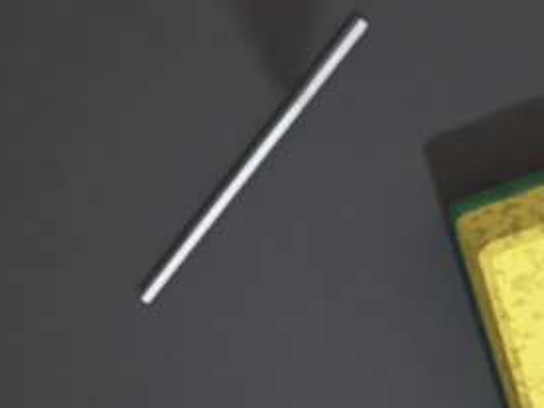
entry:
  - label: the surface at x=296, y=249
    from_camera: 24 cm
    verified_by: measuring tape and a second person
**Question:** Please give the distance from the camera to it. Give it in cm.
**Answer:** 24

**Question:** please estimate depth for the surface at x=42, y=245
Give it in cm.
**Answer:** 23

